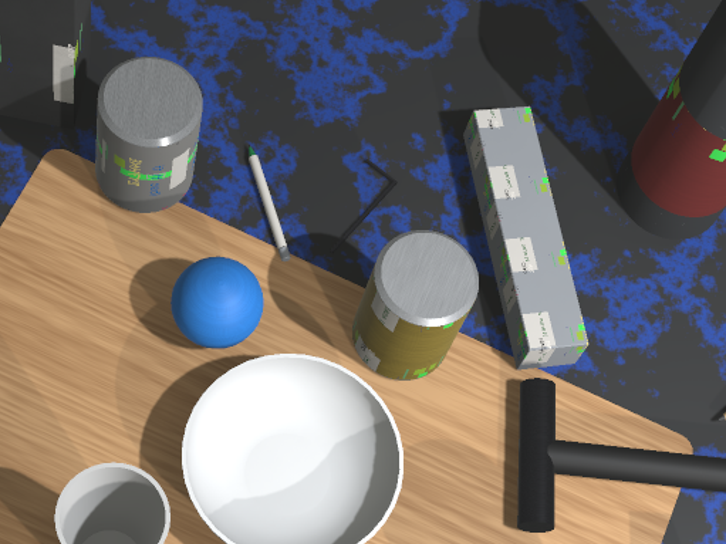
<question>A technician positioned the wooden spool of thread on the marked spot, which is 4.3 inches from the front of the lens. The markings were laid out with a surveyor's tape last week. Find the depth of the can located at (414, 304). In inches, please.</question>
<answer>46 inches</answer>
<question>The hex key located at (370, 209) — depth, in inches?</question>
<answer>51.8 inches</answer>
